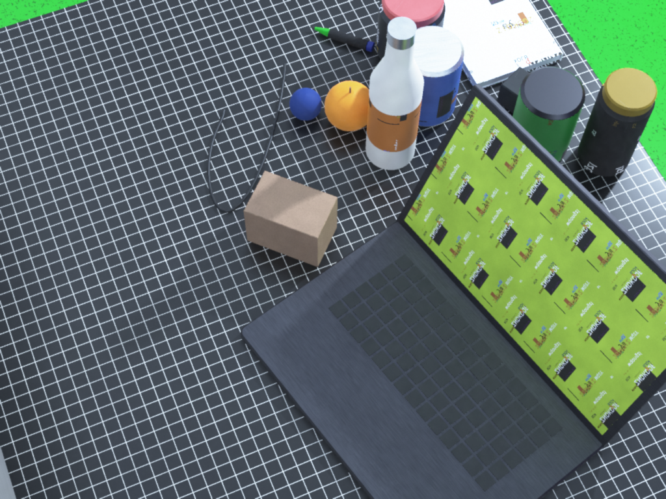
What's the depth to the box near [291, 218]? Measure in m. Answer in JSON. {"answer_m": 1.237}
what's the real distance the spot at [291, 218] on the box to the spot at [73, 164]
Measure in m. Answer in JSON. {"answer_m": 0.298}
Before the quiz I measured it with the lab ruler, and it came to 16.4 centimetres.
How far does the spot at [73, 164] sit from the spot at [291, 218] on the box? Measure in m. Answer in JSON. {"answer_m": 0.164}
